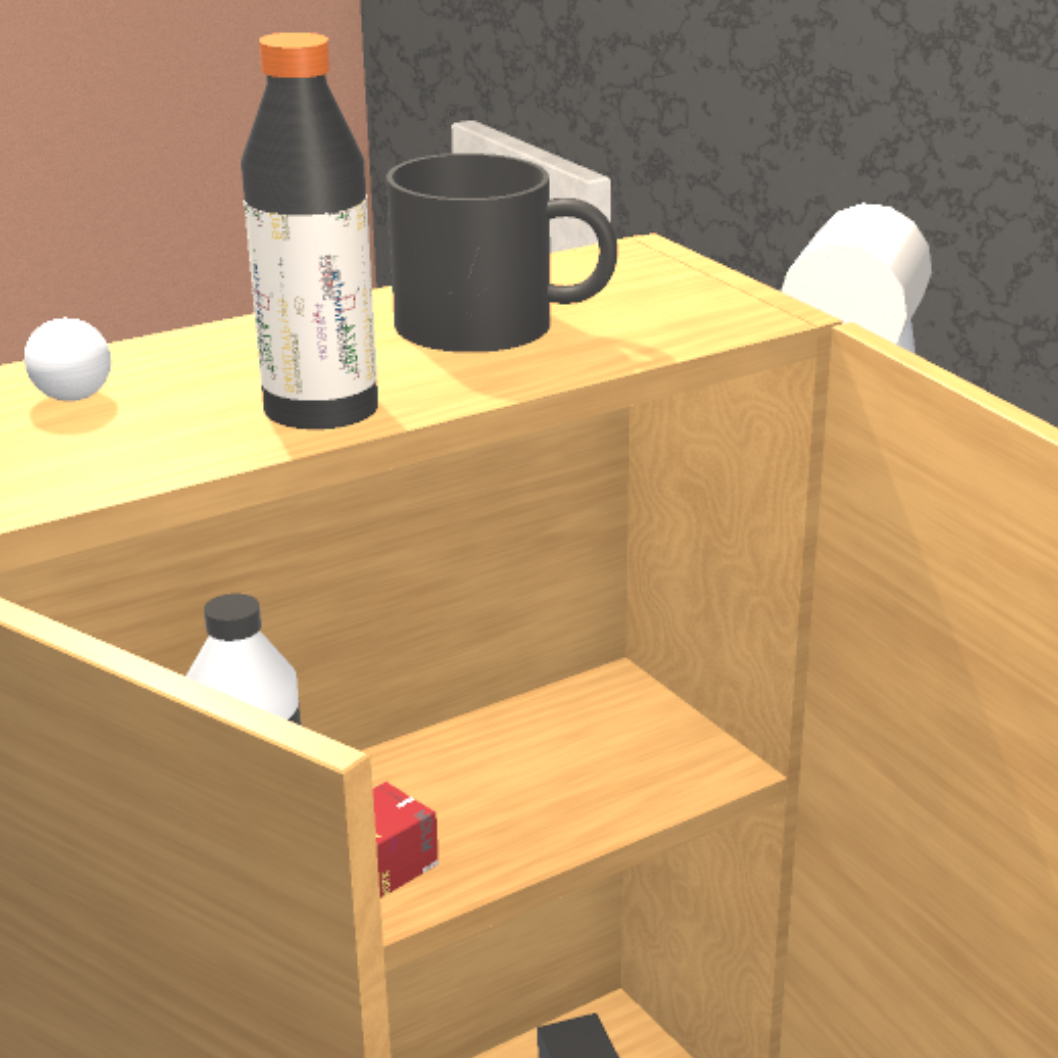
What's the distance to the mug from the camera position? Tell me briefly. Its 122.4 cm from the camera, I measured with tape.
Depth: 122.4 cm.

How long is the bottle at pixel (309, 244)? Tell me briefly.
23.3 cm.

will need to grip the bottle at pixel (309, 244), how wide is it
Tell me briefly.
6.9 cm wide.

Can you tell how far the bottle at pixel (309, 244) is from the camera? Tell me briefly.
108.1 cm from the camera.

